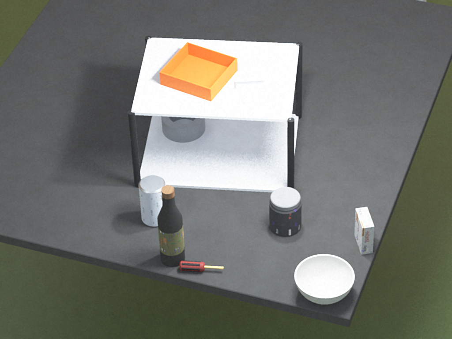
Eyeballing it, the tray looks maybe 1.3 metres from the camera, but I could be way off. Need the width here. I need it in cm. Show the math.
Distance from the camera ≈ 369.3 cm
Opposite edges: (169, 61), (228, 81)
Apparent span = √((228 − 169)² + (81 − 61)²) = 62 px
Focal length ≈ 1480 px
Real span = distance from the camera × apparent span / focal length = 369.3 × 62 / 1480 = 15.5 cm
